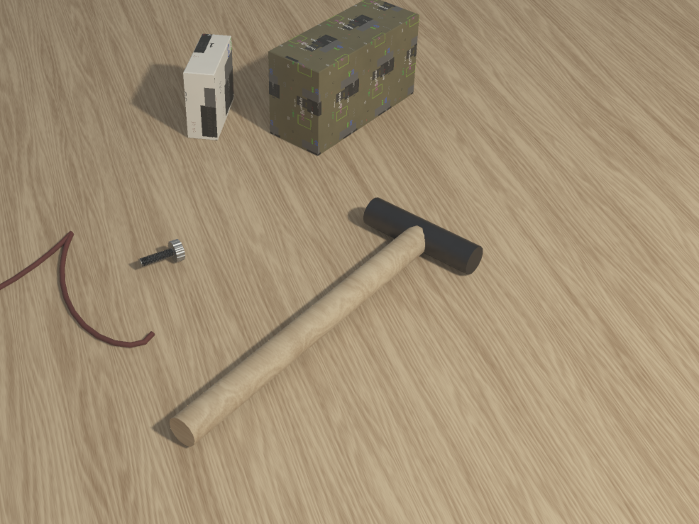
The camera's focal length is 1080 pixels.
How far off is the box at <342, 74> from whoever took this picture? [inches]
40.6 inches.
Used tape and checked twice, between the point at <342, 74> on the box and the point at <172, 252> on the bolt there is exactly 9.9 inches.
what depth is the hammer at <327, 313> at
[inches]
33.4 inches.
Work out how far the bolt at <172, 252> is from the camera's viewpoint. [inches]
36.2 inches.
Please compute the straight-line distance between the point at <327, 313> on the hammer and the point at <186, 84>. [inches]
12.5 inches.
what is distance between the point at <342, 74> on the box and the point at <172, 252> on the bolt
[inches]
9.9 inches.
